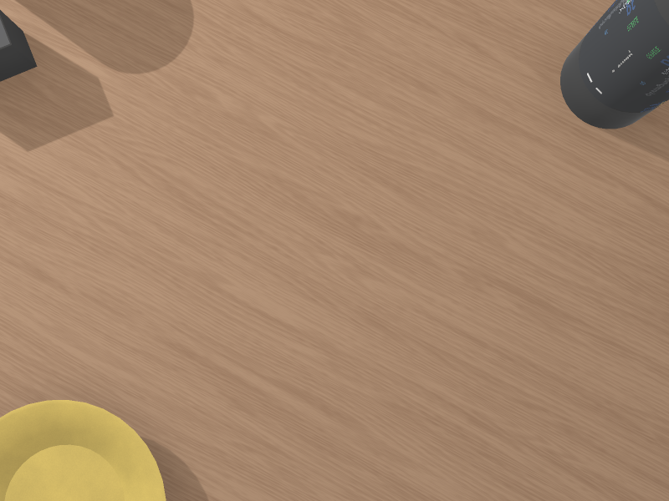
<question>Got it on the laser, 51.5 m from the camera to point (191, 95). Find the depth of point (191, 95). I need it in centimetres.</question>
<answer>About 51.5cm, going by the photo. Is 51.5 m a typo?</answer>
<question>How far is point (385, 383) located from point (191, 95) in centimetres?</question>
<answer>That's roughly 27.2cm.</answer>
